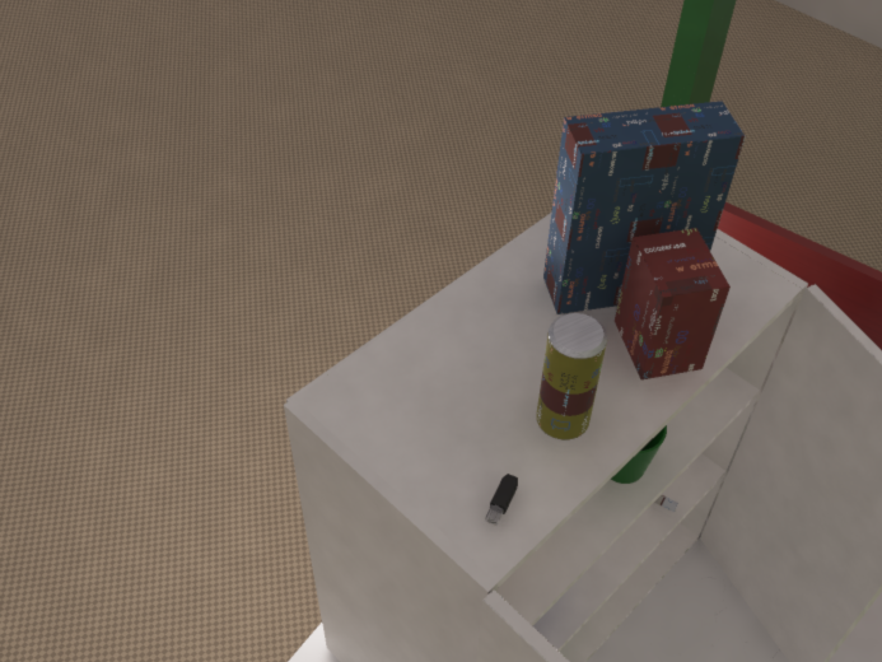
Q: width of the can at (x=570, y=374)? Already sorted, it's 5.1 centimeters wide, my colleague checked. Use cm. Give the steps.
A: True size = 5.1 cm (given)
Answer: 5.1 cm
